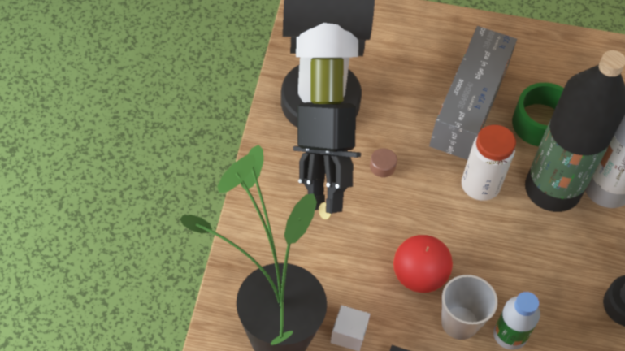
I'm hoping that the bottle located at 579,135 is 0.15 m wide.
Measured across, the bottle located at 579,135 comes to 0.09 m.
